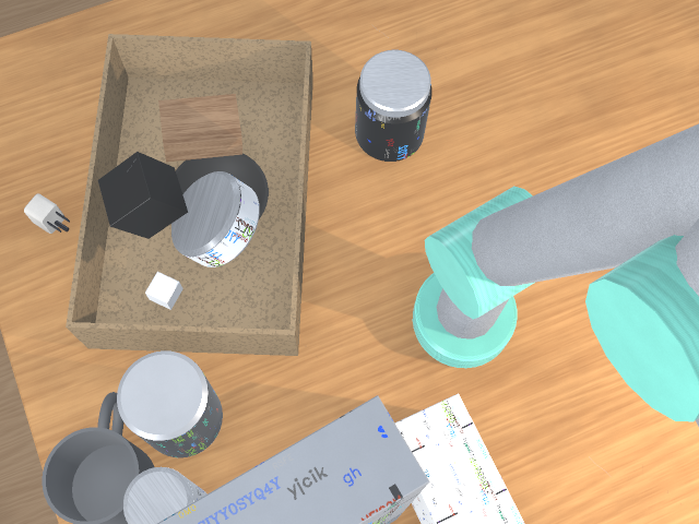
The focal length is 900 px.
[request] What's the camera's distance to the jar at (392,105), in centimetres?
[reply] The range from the camera to the jar at (392,105) is 82.7 centimetres.
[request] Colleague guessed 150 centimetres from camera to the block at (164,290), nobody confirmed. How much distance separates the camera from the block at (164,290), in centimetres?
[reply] The block at (164,290) sits 84.6 centimetres from the camera.
